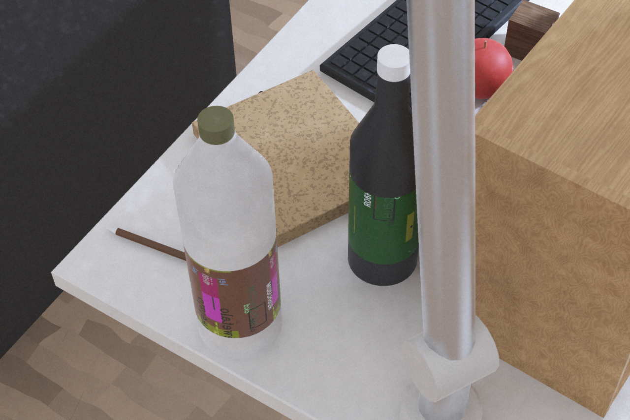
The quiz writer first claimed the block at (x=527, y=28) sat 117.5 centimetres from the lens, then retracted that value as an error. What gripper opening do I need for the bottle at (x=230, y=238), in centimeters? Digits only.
8.5
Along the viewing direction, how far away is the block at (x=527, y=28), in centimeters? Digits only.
134.9
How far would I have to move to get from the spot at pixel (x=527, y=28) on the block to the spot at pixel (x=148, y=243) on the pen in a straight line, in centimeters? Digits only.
53.1
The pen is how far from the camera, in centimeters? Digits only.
121.1
